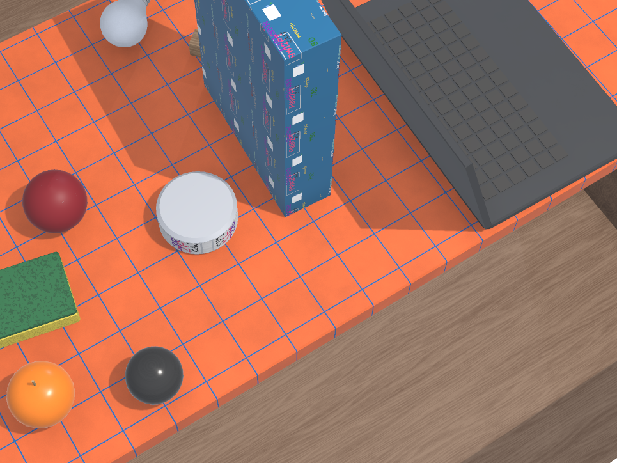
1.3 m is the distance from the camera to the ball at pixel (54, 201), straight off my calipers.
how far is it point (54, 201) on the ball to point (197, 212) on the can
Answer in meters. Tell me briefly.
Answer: Straight-line distance, point (54, 201) on the ball to point (197, 212) on the can: 0.159 m.
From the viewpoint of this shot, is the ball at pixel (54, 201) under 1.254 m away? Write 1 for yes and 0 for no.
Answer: 0
